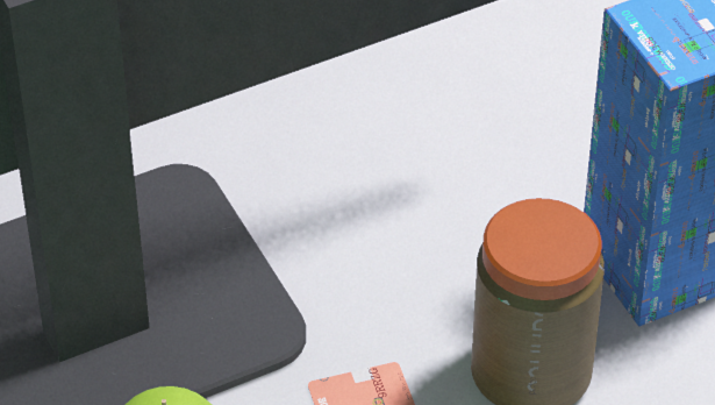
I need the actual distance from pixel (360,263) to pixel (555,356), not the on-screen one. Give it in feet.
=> 0.5
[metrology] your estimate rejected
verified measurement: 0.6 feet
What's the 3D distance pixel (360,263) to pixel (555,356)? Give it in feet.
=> 0.6
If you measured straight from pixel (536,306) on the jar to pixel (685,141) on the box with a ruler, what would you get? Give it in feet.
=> 0.4
